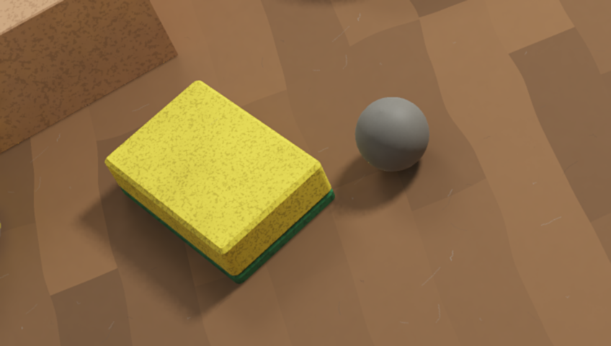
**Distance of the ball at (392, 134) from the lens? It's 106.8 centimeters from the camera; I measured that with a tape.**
The depth is 106.8 centimeters.

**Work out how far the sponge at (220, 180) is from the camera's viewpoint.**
It's 109.6 centimeters away.

